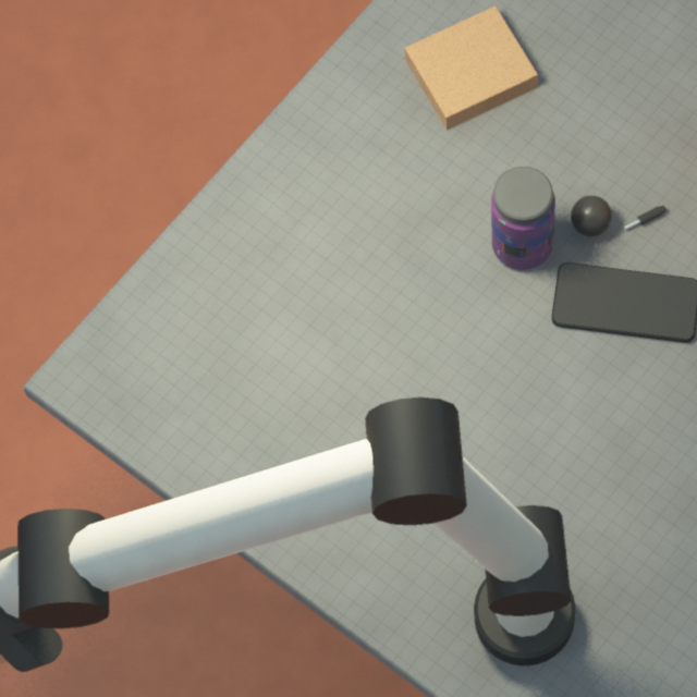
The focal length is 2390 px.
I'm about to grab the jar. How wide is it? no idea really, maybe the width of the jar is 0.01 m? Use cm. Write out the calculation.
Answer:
Depth: about 237.6 cm
Edges: (491, 218), (553, 218)
Span in the image = 553 - 491 = 62 px
Physical span = depth * span in the image / focal length = 237.6 * 62 / 2390 = 6.2 cm
